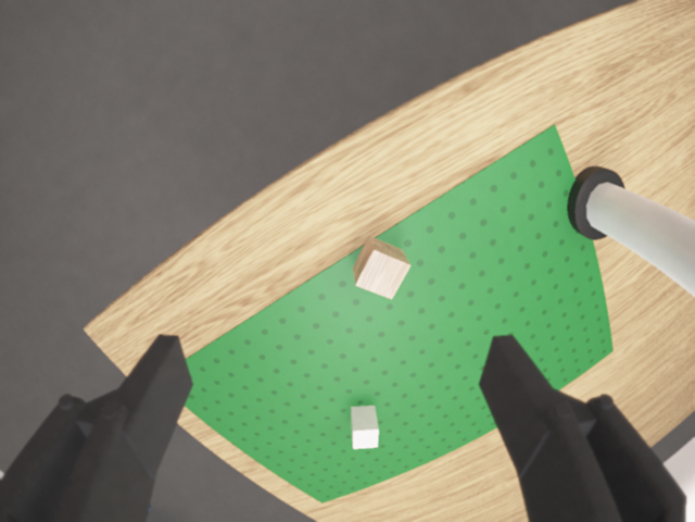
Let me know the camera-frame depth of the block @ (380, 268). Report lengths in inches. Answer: Estimated at 13.3 in.
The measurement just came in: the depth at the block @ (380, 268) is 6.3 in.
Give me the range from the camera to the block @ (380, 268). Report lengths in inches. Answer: 6.3 in.
